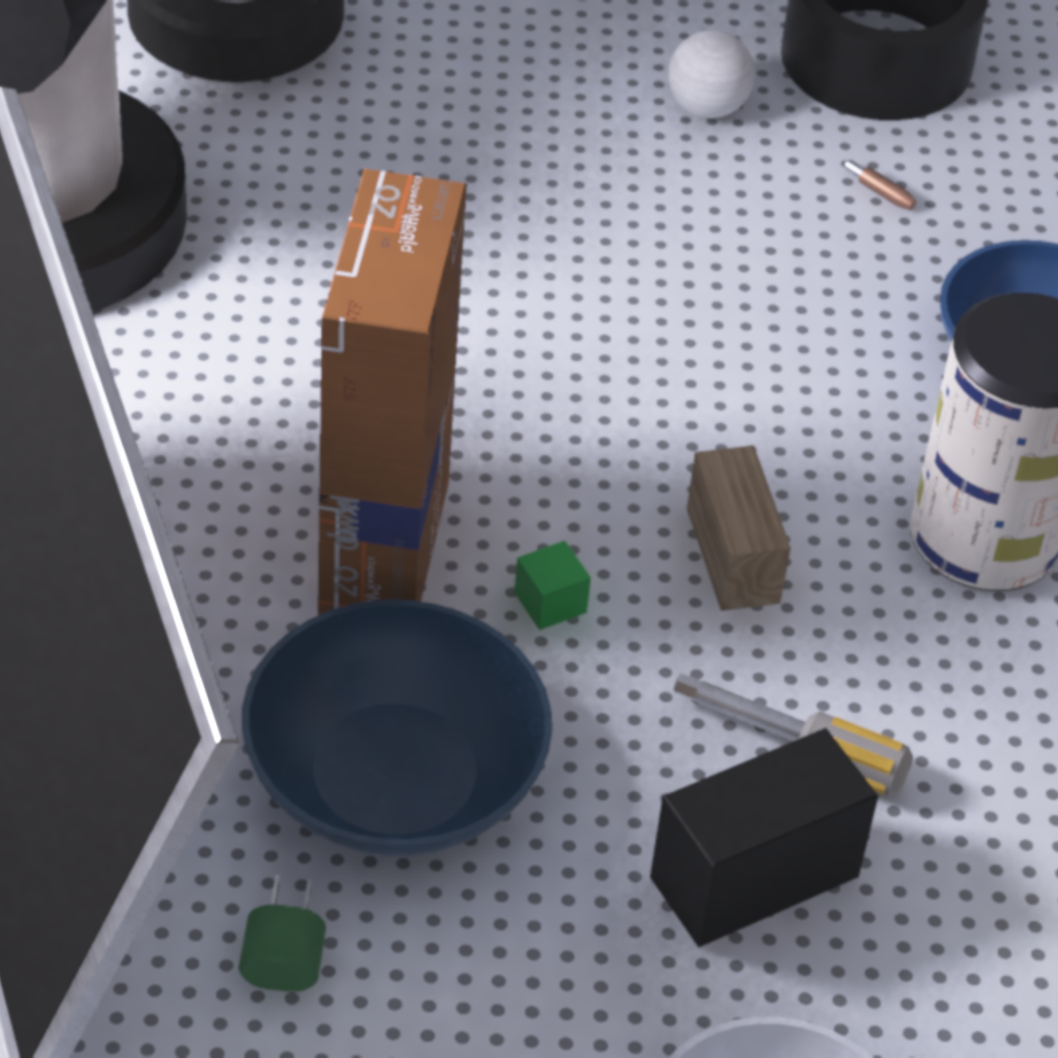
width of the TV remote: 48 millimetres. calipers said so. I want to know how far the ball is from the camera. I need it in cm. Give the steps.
Real span ≈ 4.1 cm
Endpoints: (669, 74), (753, 74)
Span in pixels = 753 - 669 = 84 px
Focal length ≈ 3020 px
Depth = focal length * real span / span in pixels = 3020 * 4.1 / 84 = 147.4 cm
